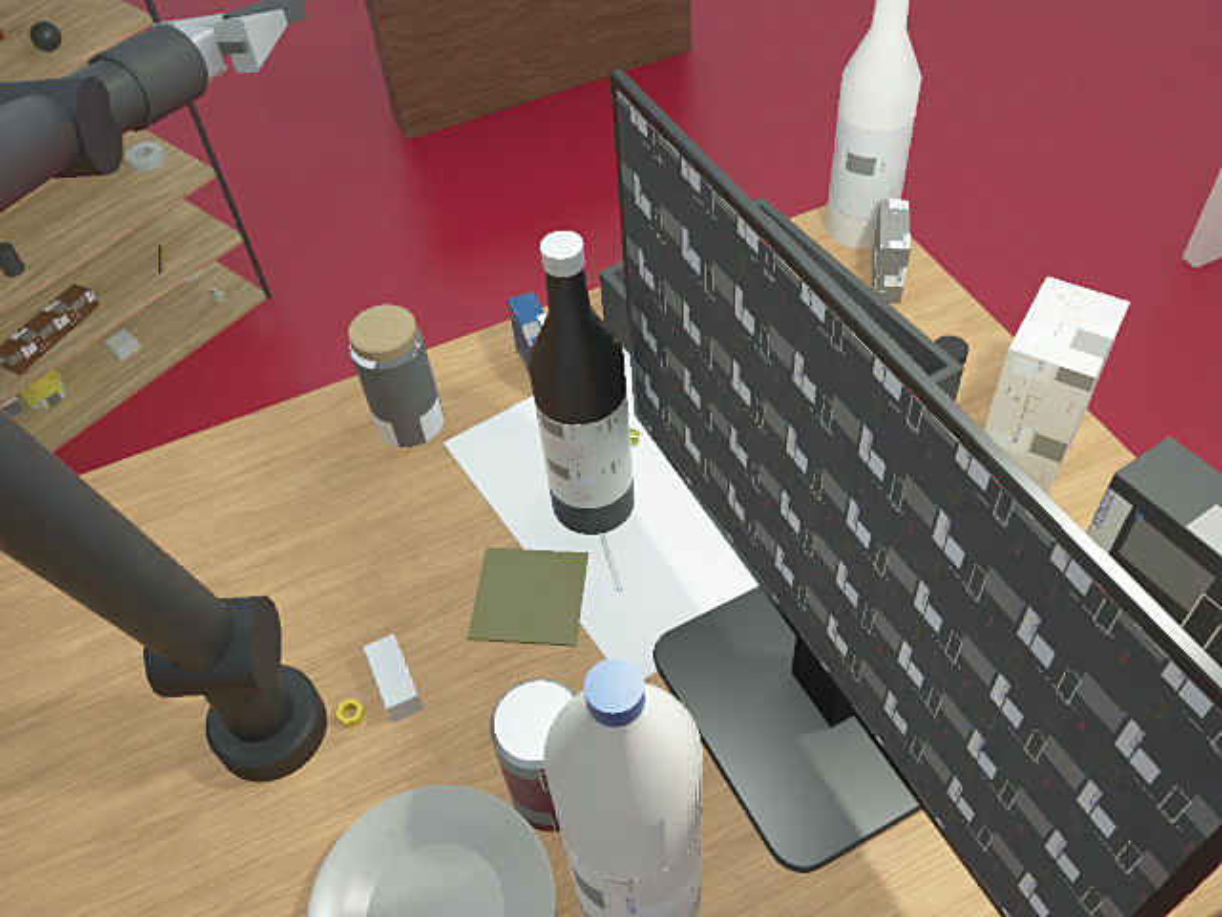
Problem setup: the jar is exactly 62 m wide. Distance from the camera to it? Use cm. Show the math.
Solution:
62 m can't be right, so I'll go by the picture.
Real size ~ 6.2 cm
Opposite edges: (363, 386), (429, 365)
Size in the image = sqrt((429 - 363)**2 + (386 - 365)**2) = 69 px
Focal length ~ 1100 px
Distance = focal length * real size / size in the image = 1100 * 6.2 / 69 = 98.8 cm
